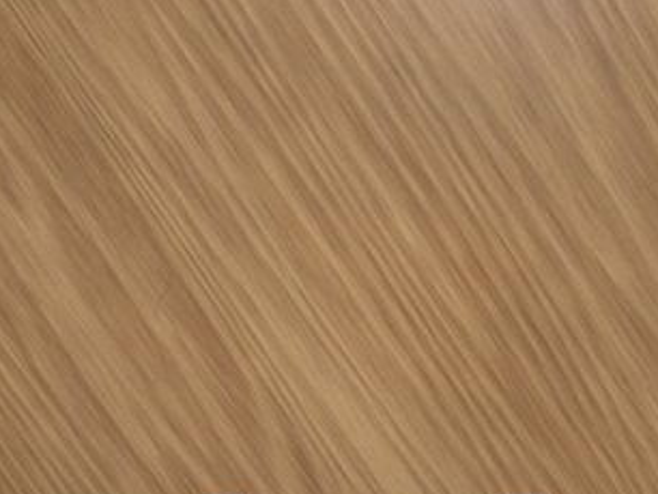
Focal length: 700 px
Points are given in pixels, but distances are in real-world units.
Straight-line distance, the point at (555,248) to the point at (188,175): 8.5cm.
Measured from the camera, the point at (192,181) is 16.8cm away.
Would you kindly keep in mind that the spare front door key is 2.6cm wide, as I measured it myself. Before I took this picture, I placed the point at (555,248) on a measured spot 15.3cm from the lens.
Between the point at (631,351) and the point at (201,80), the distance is 11.4cm.
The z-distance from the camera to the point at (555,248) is 15.3cm.
